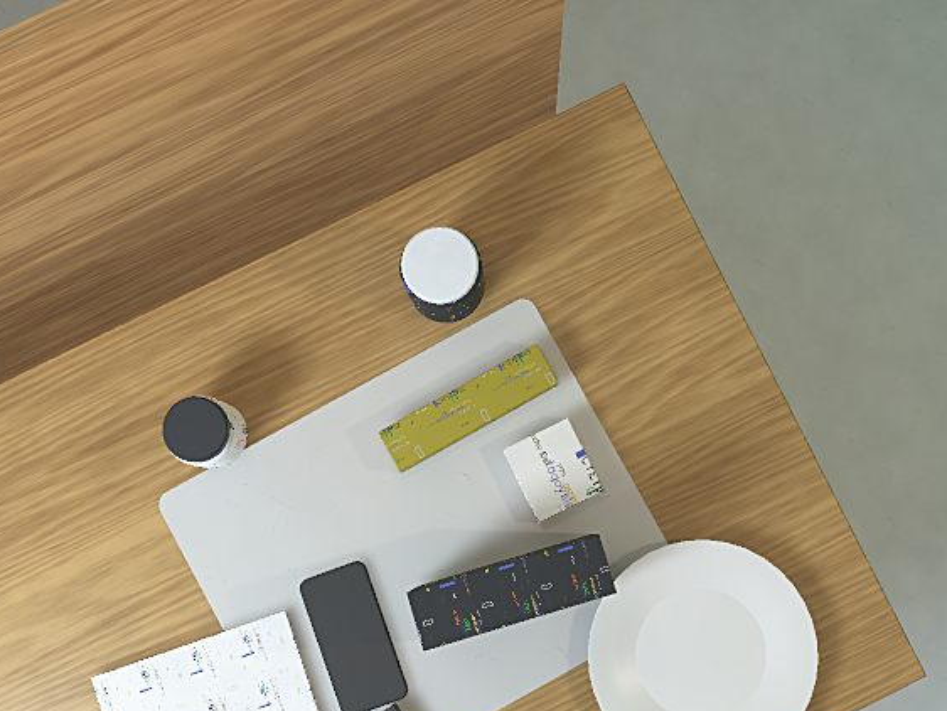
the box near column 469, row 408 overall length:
0.2 metres.
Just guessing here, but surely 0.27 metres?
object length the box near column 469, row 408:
0.2 metres.
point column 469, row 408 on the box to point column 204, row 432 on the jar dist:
0.28 metres.
